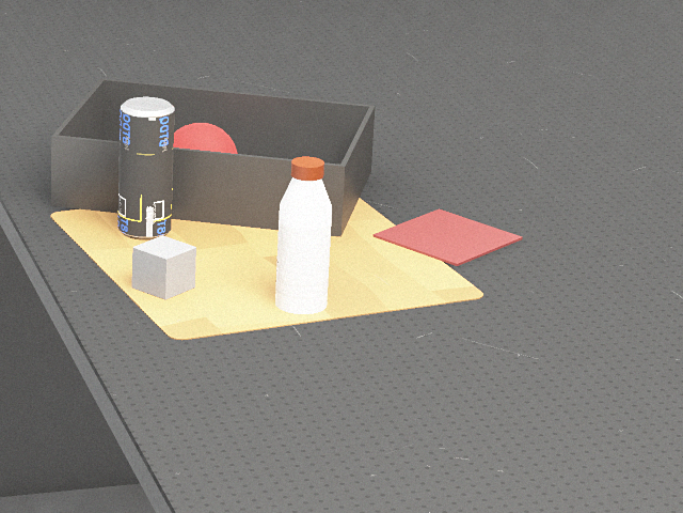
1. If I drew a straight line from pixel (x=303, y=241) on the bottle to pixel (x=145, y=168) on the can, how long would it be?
~0.23 m
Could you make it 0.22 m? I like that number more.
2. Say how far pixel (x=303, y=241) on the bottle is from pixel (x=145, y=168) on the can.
~0.23 m
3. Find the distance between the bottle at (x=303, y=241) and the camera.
~2.38 m
